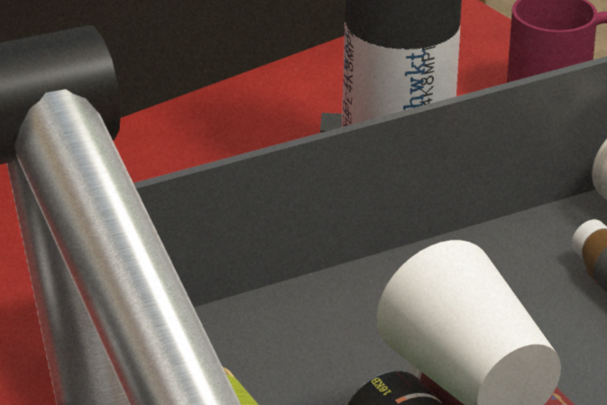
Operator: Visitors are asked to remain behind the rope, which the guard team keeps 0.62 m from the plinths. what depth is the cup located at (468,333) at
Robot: The depth of the cup located at (468,333) is 1.58 m.
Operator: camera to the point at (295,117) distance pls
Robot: Relative to the camera, the point at (295,117) sits at a depth of 2.07 m.
